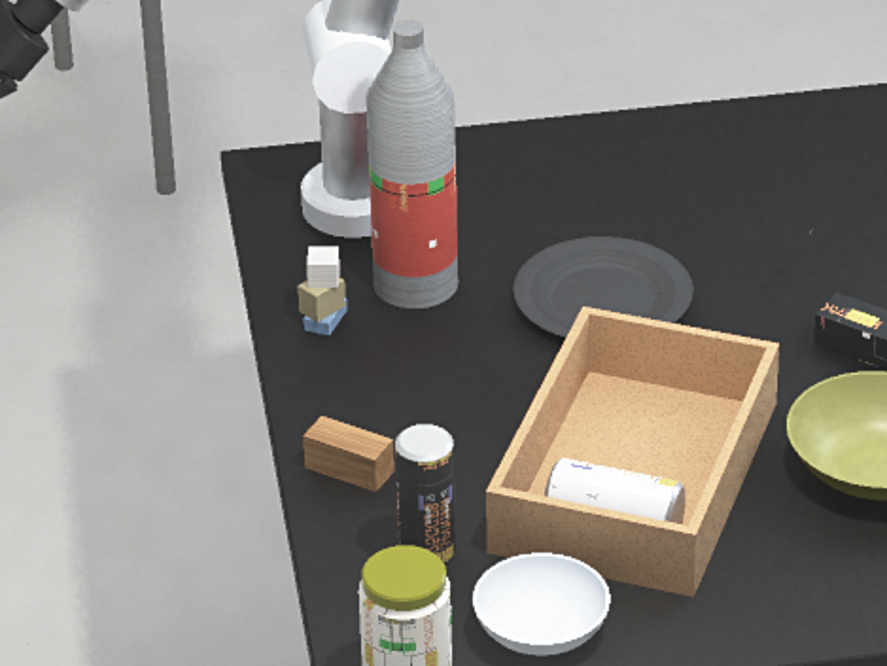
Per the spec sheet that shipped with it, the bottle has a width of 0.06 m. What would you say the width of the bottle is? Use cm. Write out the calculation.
Real size ≈ 6.0 cm, as given
There's nothing to calculate: the width is 6.0 cm.
